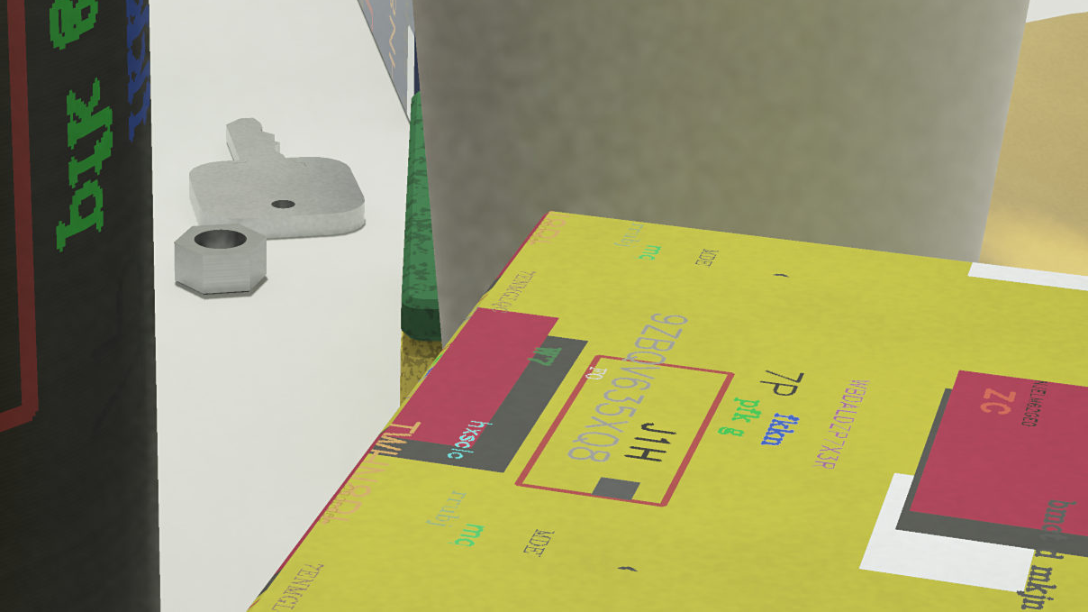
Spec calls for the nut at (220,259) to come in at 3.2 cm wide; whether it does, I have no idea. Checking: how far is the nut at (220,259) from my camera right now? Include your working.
True size: about 1.4 cm
Opposite edges: (175, 260), (266, 257)
Size in the image = sqrt((266 - 175)^2 + (260 - 257)^2) = 91 px
Focal length: about 3090 px
Distance = focal length * true size / size in the image = 3090 * 1.4 / 91 = 47.5 cm
